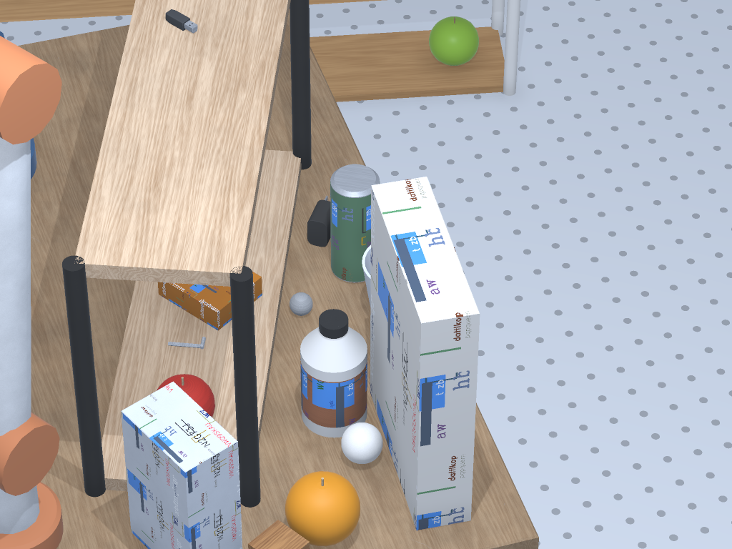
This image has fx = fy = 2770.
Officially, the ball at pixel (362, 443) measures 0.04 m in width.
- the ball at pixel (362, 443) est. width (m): 0.04
